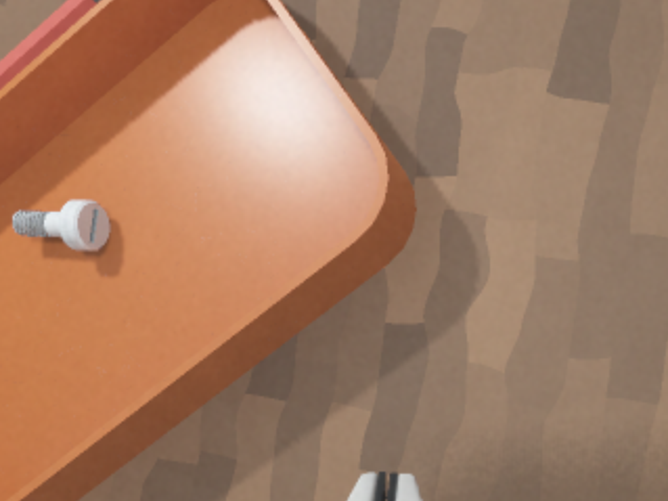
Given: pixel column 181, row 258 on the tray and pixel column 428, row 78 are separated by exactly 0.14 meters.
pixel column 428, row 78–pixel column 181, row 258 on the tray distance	0.14 meters
